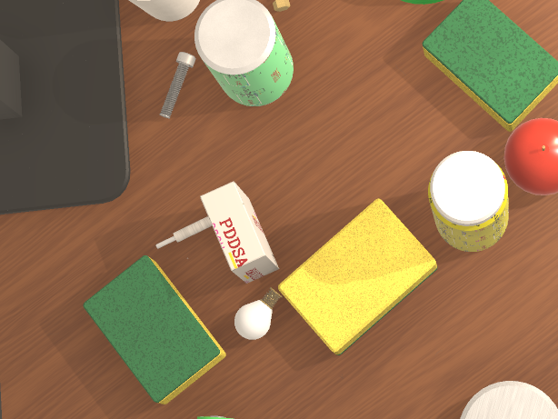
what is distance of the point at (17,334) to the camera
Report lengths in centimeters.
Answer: Approximately 148 centimetres
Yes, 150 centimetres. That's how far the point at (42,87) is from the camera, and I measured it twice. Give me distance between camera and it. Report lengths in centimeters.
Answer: 150 centimetres
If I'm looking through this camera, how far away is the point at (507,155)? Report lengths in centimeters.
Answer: Approximately 140 centimetres
